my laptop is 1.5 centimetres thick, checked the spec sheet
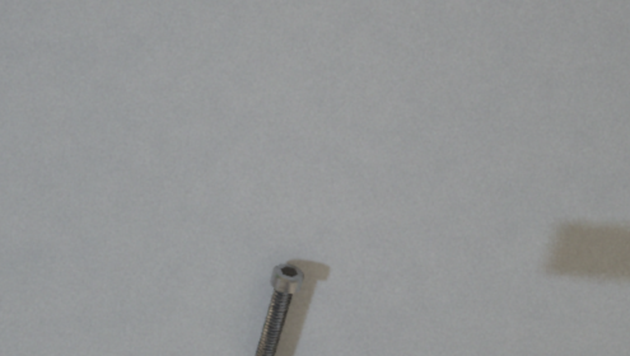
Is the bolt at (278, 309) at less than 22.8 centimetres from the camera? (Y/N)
Y
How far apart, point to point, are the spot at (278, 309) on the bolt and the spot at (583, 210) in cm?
8.9 centimetres
